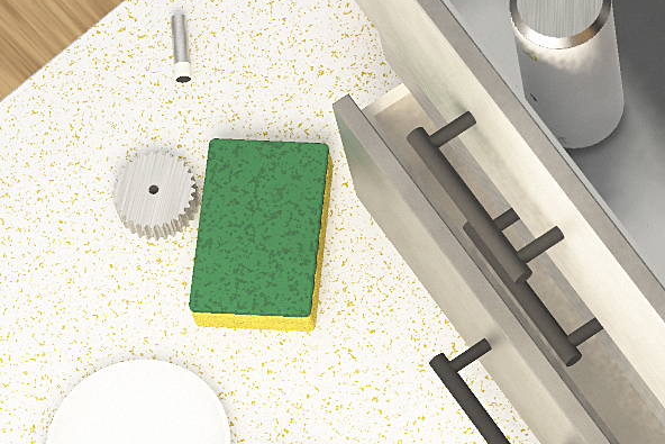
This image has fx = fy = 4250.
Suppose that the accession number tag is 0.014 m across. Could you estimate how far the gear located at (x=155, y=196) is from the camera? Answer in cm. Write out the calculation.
Real size ≈ 5.2 cm
Edges: (117, 211), (195, 180)
Size in pixels = √((195 - 117)² + (211 - 180)²) = 84 px
Distance from the camera = focal length · real size / size in pixels = 4250 · 5.2 / 84 = 263.1 cm
